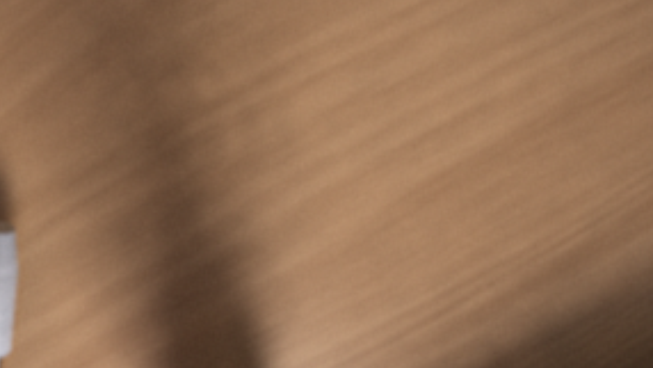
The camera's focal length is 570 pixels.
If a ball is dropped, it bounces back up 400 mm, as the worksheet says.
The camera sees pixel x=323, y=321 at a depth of 96 mm.
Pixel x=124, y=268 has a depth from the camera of 86 mm.
